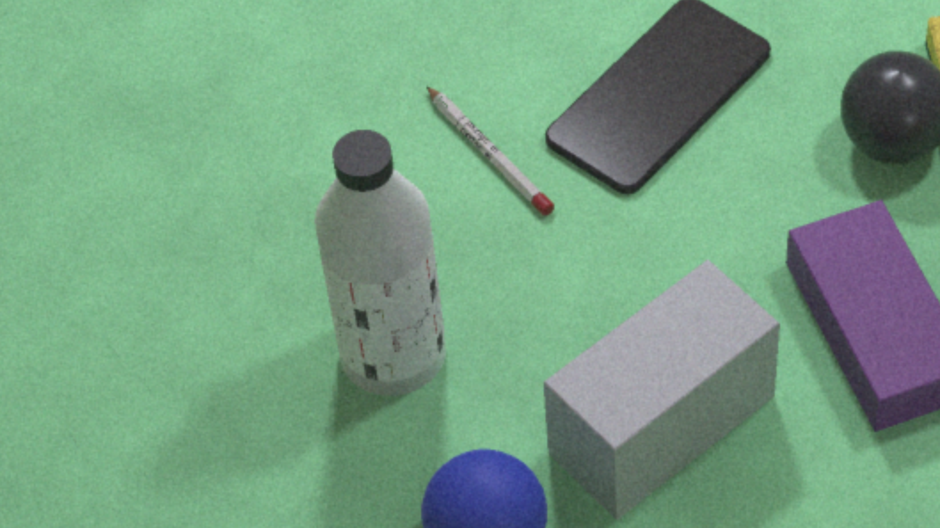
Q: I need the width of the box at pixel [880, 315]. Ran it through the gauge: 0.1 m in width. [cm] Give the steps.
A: True size: about 10.0 cm (from the question)
There's nothing to calculate: the width is 10.0 cm.
